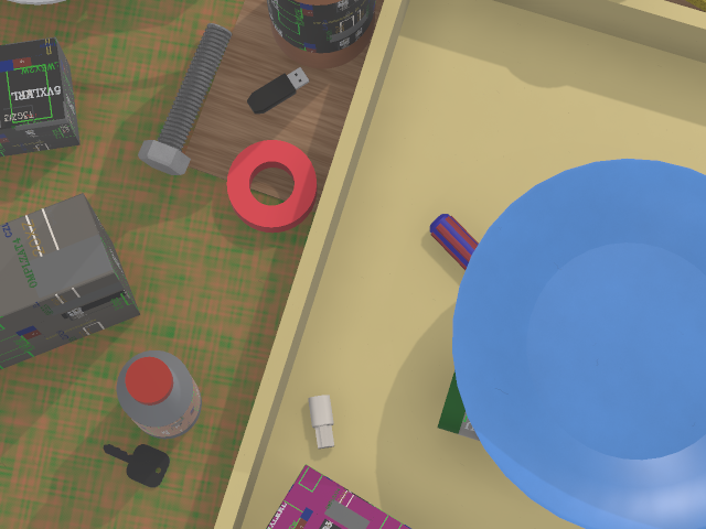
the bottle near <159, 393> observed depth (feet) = 4.5
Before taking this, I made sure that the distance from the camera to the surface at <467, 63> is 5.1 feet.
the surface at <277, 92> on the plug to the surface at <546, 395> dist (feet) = 1
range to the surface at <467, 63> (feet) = 5.1
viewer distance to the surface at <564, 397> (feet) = 4.7
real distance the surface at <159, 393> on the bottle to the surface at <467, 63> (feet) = 1.1
